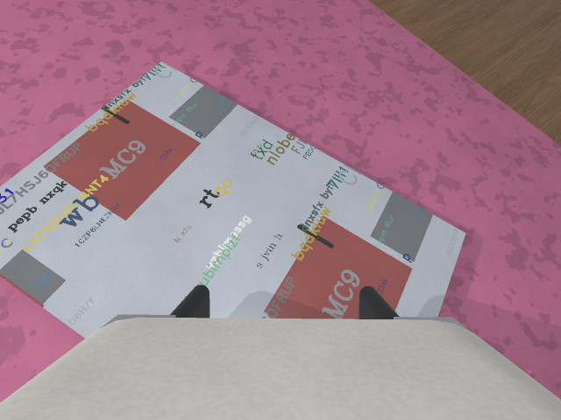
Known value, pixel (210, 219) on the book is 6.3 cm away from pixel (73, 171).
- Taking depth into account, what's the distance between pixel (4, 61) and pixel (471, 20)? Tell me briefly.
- Straight line: 168.9 cm.
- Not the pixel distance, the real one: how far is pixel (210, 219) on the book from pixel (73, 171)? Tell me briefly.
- 6.3 cm
